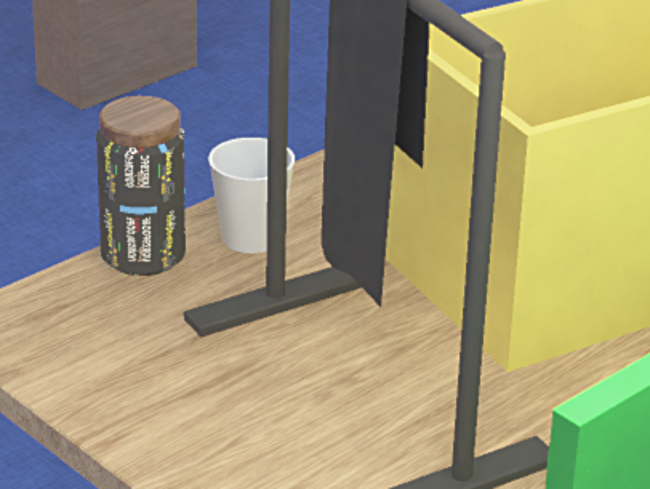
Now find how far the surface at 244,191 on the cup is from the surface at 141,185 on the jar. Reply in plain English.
Somewhere around 0.1 m.
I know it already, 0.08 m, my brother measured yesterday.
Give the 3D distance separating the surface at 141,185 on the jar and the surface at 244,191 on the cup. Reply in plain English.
The stated value is 0.08 m.
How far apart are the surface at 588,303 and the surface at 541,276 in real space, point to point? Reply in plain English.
Straight line: 0.05 m.
